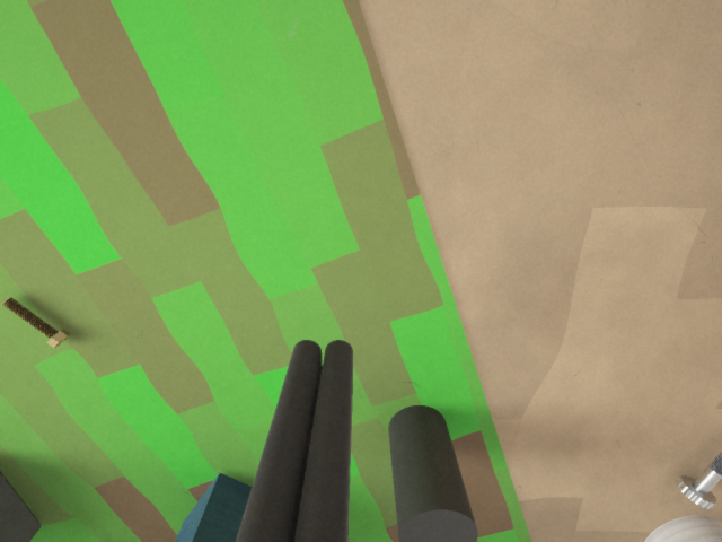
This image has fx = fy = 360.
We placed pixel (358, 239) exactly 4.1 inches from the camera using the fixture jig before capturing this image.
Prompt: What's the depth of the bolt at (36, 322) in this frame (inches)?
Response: 4.3 inches

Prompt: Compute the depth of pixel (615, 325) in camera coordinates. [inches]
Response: 4.5 inches

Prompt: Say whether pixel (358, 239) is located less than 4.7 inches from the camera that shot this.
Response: Yes

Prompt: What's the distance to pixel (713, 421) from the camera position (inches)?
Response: 5.1 inches

